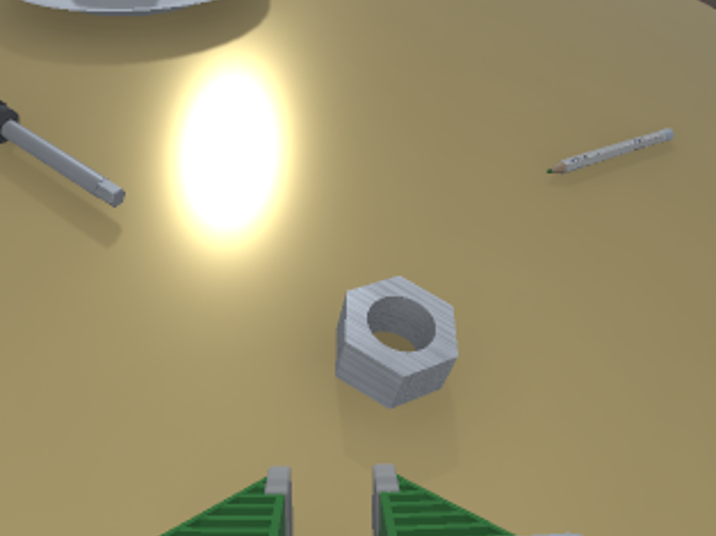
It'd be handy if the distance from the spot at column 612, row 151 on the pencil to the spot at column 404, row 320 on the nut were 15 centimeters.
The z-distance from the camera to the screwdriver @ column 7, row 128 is 27 centimeters.
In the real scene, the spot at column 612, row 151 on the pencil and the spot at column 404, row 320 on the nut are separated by 20 centimeters, point to point.
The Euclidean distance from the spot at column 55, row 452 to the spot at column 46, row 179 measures 14 centimeters.
